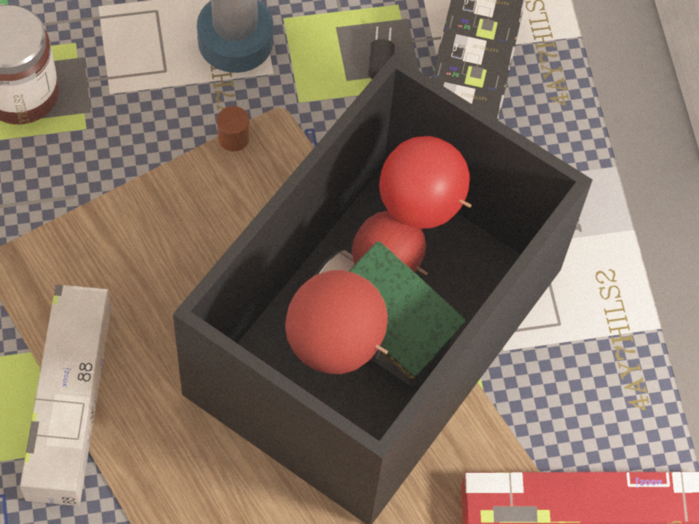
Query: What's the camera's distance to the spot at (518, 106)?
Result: 1.65m
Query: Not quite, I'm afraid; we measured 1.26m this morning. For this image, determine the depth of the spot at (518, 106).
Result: 1.26m
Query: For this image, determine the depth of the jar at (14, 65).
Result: 1.17m
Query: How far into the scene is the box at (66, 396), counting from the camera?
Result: 1.11m
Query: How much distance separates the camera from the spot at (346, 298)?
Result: 1.02m
